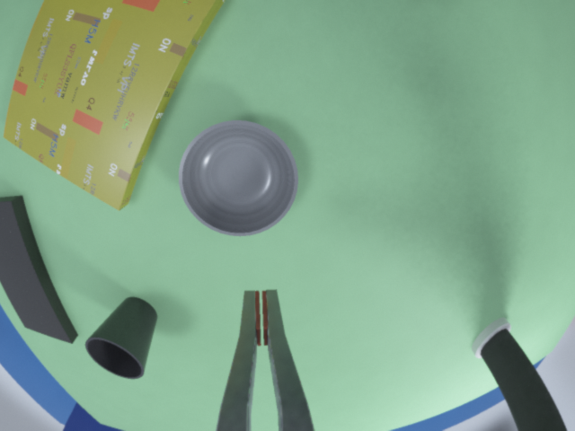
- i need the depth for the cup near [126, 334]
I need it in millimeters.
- roughly 208 mm
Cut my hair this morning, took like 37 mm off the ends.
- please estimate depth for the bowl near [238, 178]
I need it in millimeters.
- roughly 220 mm
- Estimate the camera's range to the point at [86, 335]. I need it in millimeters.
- roughly 295 mm
